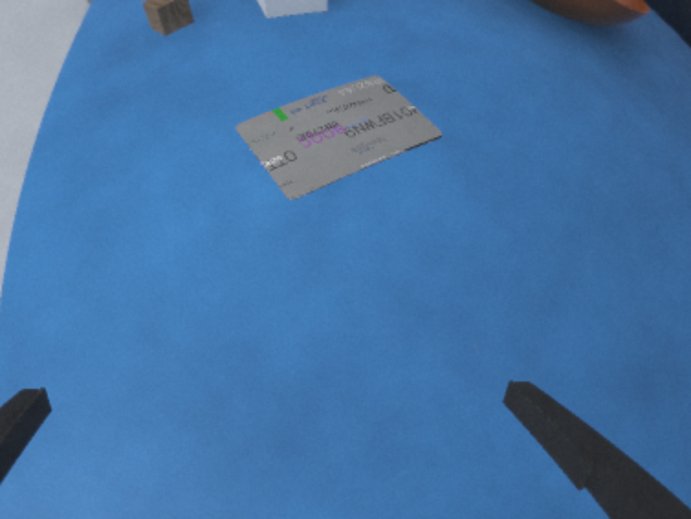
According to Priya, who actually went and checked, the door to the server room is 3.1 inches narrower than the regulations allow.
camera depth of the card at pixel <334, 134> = 6.9 inches.
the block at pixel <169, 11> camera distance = 8.1 inches.
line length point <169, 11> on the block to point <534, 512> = 12.9 inches.
